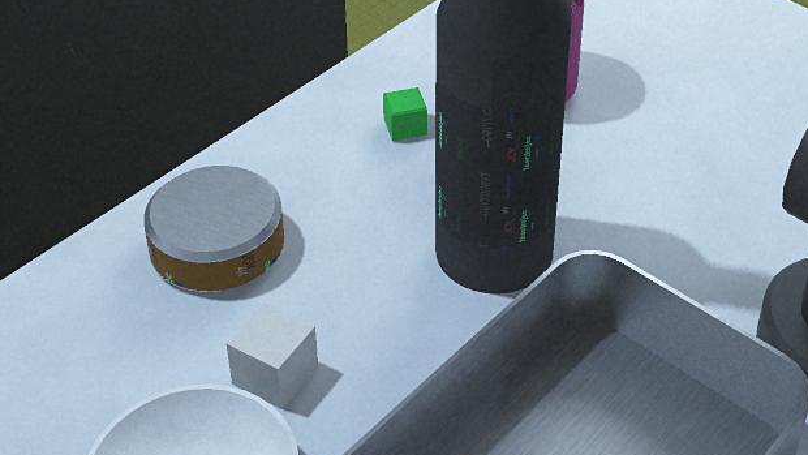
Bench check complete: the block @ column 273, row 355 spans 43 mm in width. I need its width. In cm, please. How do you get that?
Actual span = 4.3 cm (given)
Answer: 4.3 cm
